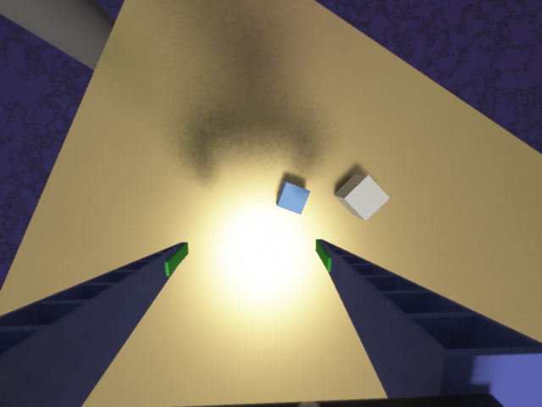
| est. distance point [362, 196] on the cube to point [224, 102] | 17.2 centimeters. |
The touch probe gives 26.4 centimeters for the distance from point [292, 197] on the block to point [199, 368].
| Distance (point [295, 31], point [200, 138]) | 15.7 centimeters. |
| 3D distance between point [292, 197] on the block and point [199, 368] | 26.4 centimeters. |
